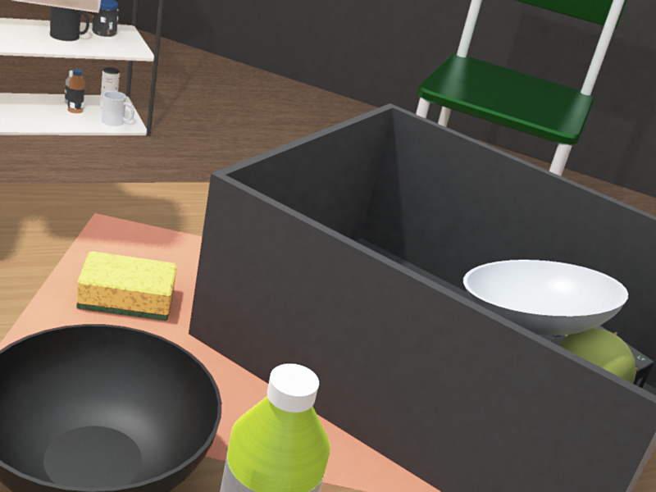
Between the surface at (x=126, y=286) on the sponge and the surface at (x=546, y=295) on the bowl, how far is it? 38.2 cm
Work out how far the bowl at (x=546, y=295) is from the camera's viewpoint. 77.8 cm
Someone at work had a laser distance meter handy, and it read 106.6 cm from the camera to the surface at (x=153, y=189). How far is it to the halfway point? 53.3 cm
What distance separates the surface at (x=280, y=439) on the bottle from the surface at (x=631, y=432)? 24.6 cm
